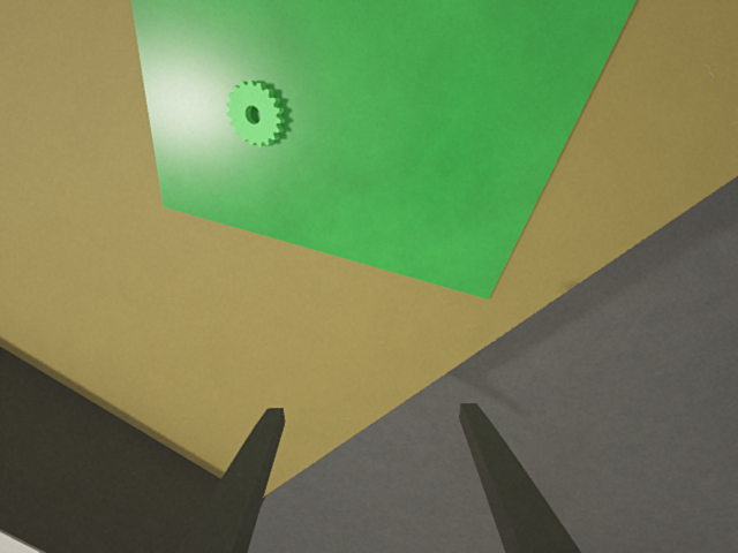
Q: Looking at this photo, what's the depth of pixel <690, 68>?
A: about 7.8 in
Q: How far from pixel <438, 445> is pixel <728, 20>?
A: about 63.3 in
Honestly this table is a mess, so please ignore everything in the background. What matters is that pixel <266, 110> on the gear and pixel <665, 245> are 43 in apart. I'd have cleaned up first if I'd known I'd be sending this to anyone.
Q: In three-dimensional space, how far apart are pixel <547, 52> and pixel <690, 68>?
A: about 3.5 in
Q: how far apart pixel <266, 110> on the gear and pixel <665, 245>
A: 43 in
